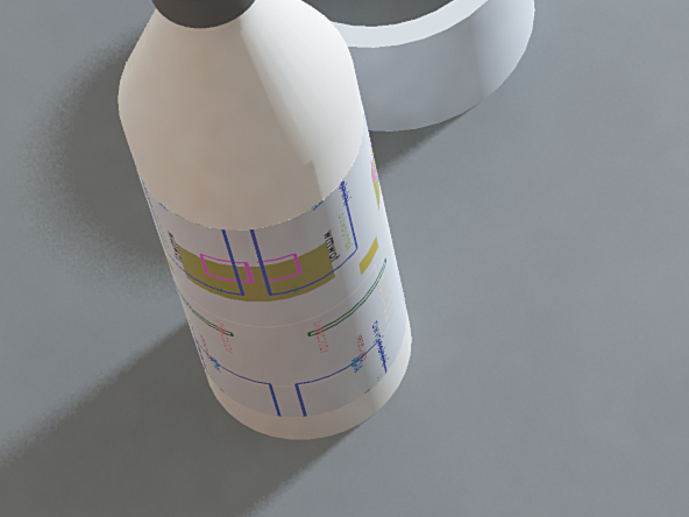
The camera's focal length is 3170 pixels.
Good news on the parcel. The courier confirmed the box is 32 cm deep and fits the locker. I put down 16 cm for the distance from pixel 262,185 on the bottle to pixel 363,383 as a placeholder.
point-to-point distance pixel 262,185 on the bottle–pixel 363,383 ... 12 cm
